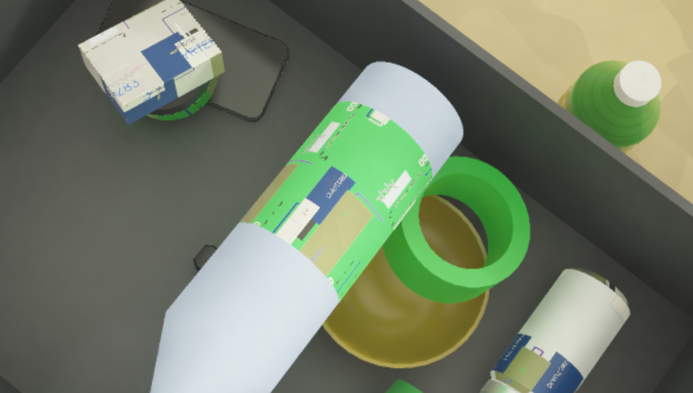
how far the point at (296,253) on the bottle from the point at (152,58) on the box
216 millimetres
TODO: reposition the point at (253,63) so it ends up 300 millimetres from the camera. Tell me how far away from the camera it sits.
919 millimetres
